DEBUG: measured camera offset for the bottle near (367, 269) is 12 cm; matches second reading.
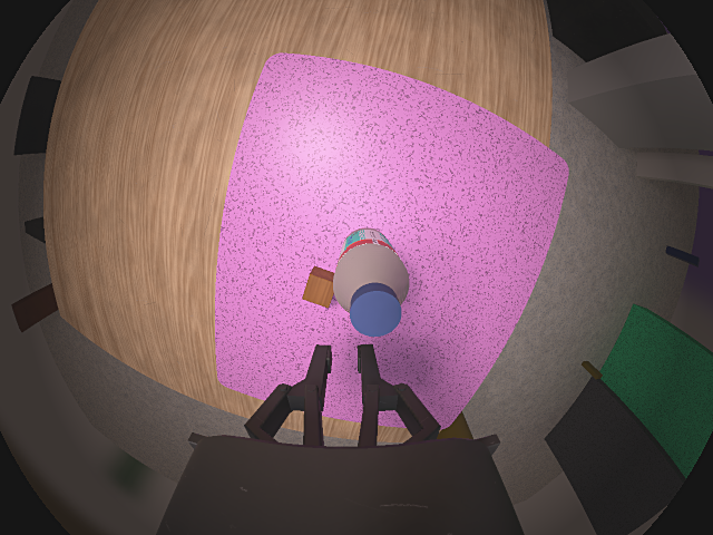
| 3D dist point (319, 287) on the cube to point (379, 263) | 9 cm |
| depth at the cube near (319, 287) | 20 cm |
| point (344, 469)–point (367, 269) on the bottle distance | 9 cm |
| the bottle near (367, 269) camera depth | 12 cm |
